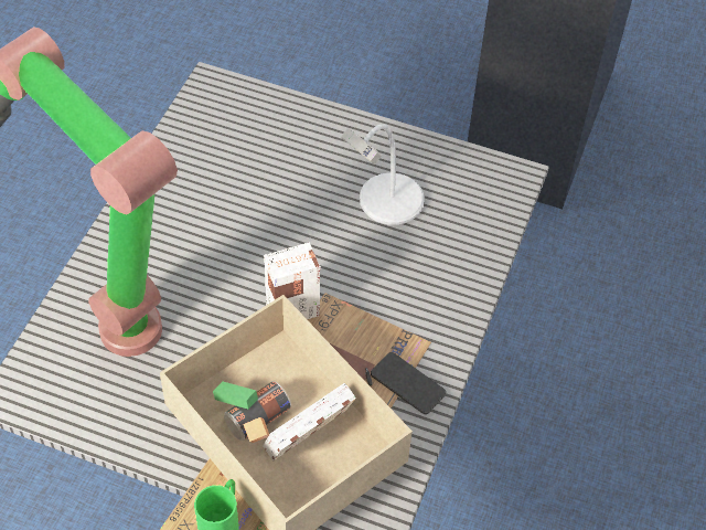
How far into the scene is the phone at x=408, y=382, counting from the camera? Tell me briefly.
2.57 metres from the camera.

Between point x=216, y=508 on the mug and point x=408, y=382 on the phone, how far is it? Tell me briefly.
About 0.47 metres, straight-line.

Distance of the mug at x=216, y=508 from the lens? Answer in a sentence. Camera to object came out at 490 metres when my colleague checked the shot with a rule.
It looks closer to 2.37 metres, so I'd double-check that 490 metres.

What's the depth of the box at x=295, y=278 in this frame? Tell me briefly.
Maybe 2.53 metres.

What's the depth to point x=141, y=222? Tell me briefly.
Estimated at 2.21 metres.

